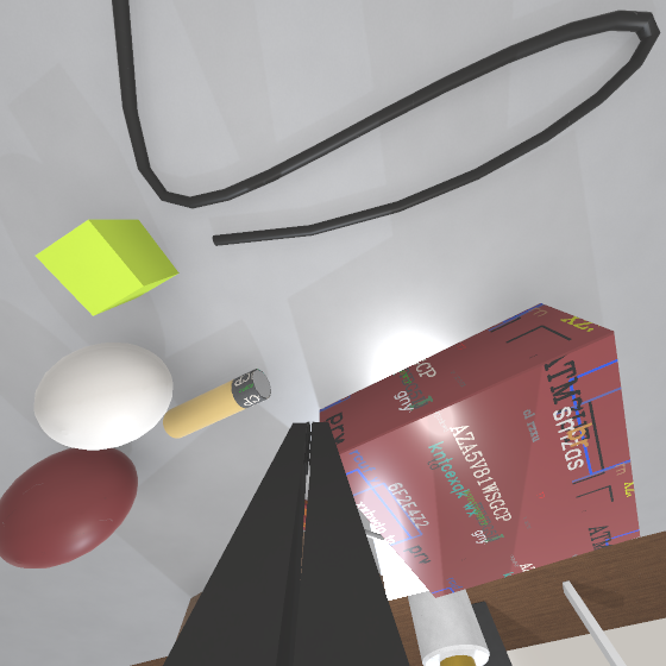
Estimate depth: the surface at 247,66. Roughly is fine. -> 0.11 metres.
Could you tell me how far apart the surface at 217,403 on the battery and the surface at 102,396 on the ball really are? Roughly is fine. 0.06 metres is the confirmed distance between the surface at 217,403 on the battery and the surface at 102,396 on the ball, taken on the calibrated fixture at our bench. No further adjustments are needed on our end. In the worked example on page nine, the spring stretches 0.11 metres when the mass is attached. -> 0.06 metres.
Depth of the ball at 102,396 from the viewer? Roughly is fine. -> 0.13 metres.
